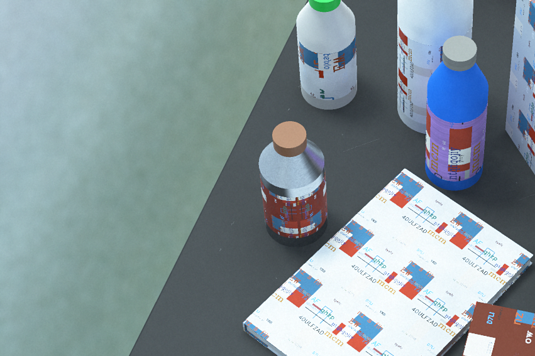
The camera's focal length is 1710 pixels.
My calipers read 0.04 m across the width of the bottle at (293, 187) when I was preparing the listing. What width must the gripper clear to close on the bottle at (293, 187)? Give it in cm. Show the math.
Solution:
Actual size ≈ 4.0 cm (given)
No estimate is needed, so the answer is 4.0 cm.
